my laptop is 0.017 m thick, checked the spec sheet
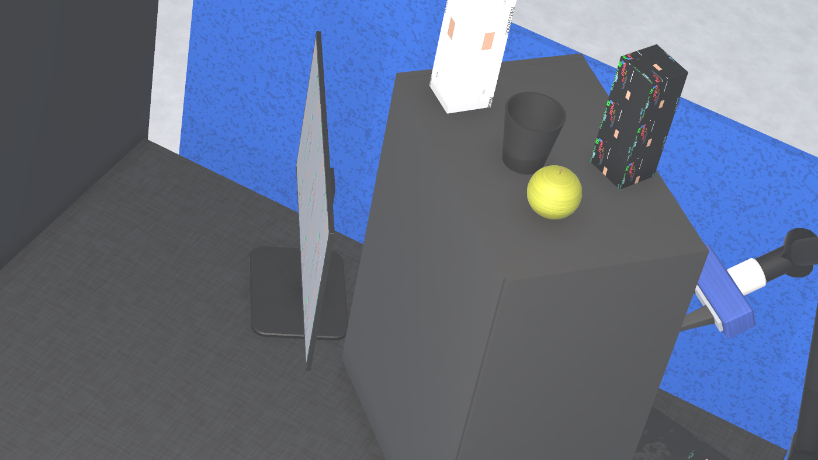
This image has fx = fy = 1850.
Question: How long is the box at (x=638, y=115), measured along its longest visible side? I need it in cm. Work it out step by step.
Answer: Depth ≈ 262.1 cm
Endpoints: (615, 185), (660, 47)
Size in the image = sqrt((660 - 615)^2 + (185 - 47)^2) = 145 px
Real size = depth * size in the image / focal length = 262.1 * 145 / 1850 = 20.5 cm
